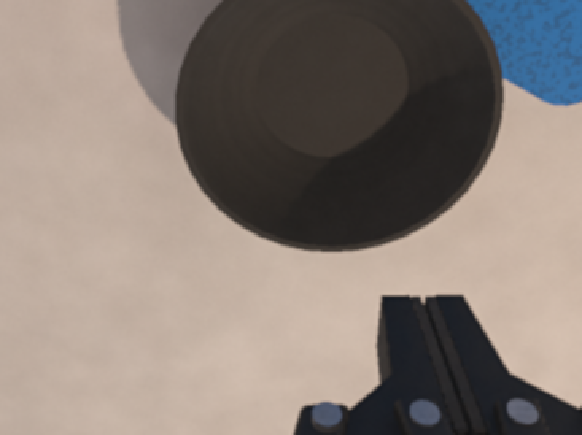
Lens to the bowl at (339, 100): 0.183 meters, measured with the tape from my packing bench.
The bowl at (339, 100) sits 0.183 meters from the camera.
